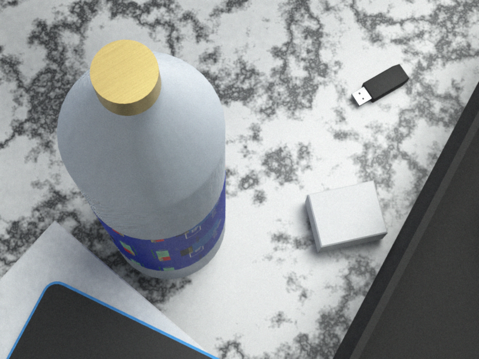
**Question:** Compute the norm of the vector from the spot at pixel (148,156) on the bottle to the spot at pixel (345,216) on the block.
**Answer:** Between the spot at pixel (148,156) on the bottle and the spot at pixel (345,216) on the block, the distance is 27.3 centimetres.

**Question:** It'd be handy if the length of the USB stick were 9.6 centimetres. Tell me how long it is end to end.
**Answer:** The longest visible dimension of the USB stick is 4.8 centimetres.

